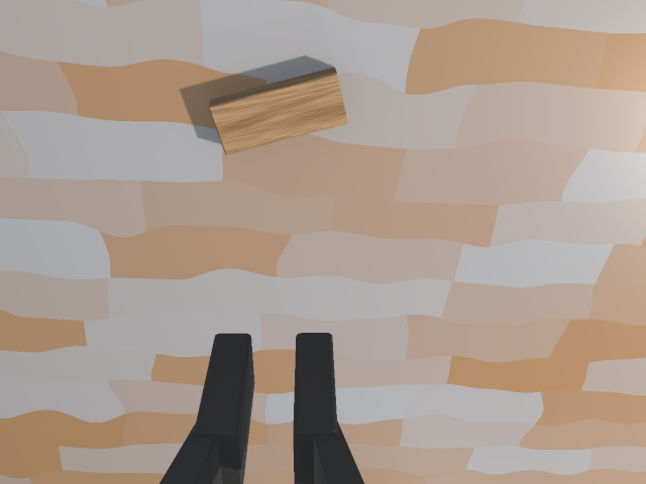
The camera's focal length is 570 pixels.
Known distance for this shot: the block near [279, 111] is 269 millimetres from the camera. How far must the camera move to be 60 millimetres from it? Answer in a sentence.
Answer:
That comes to 209 millimetres.
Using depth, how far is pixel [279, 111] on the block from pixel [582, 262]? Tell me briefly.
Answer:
Straight line: 208 millimetres.
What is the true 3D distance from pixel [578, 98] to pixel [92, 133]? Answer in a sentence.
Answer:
It comes to 246 millimetres.
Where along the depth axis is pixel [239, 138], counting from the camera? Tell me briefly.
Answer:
Depth: 274 millimetres.
